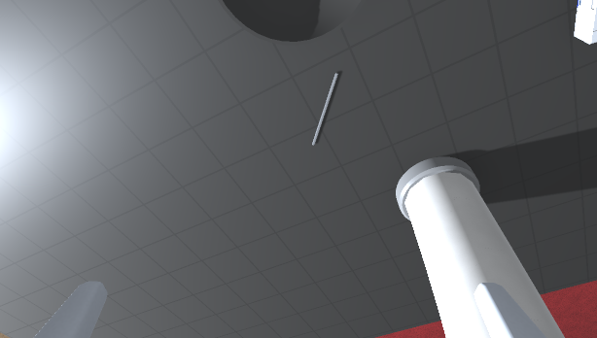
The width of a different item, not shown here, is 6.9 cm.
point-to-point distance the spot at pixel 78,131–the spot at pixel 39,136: 4.4 cm
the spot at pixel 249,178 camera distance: 43.4 cm
